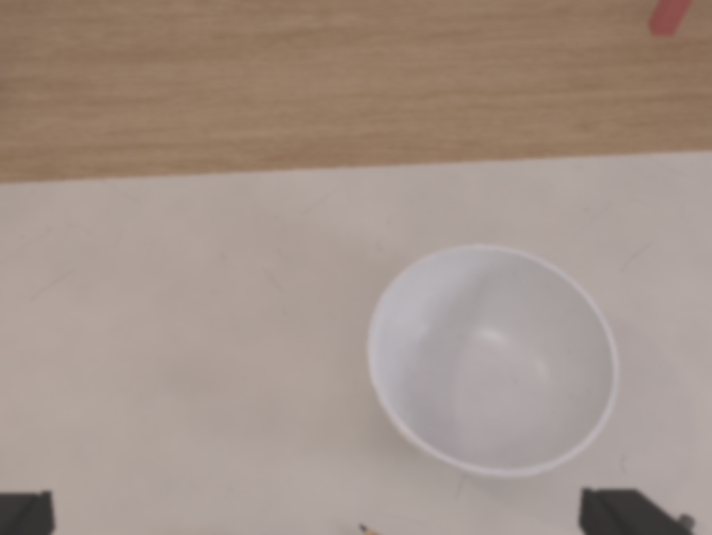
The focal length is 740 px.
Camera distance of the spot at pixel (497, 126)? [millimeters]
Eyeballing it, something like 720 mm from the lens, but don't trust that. 1565 mm
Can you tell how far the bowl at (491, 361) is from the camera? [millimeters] 451 mm
